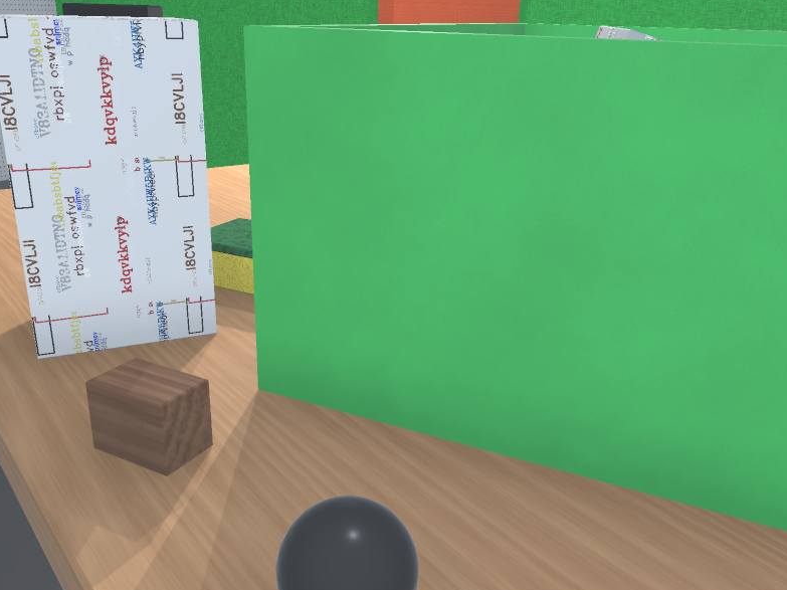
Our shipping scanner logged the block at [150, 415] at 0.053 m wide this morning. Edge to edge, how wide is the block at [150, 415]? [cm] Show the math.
Actual size ≈ 5.3 cm, as given
Answer: 5.3 cm
